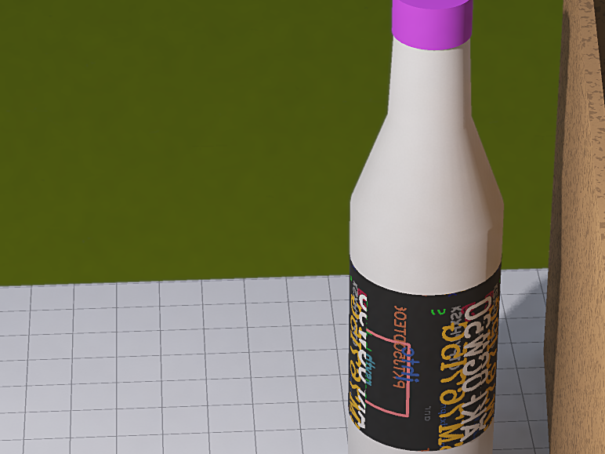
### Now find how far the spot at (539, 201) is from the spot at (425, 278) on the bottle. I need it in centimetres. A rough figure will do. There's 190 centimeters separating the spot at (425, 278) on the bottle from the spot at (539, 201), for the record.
190 centimeters

